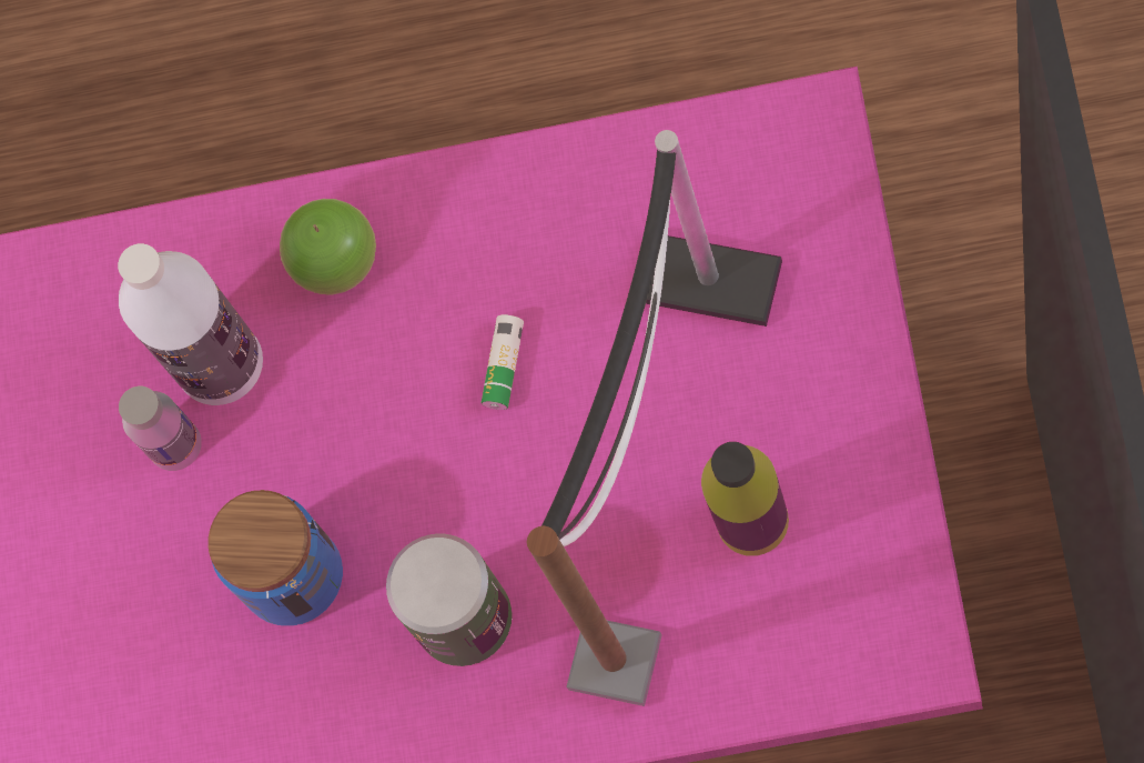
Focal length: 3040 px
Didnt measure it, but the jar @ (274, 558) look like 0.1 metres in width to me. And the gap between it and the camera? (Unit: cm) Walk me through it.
Actual span ~ 7.8 cm
Endpoints: (237, 595), (313, 519)
Span in the image = sqrt((313 - 237)**2 + (595 - 519)**2) = 107 px
Distance from the camera = focal length * actual span / span in the image = 3040 * 7.8 / 107 = 221.6 cm
